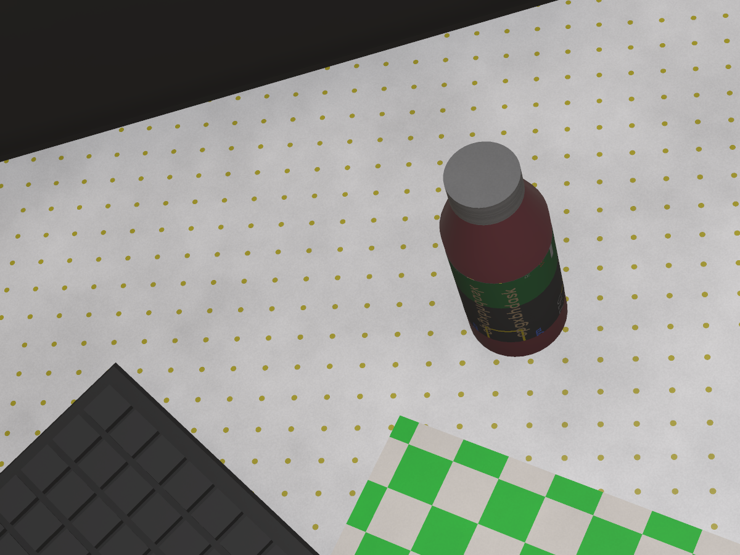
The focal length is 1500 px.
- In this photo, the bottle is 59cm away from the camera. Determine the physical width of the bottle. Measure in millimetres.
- 43 mm wide.
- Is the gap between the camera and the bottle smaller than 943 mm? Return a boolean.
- True
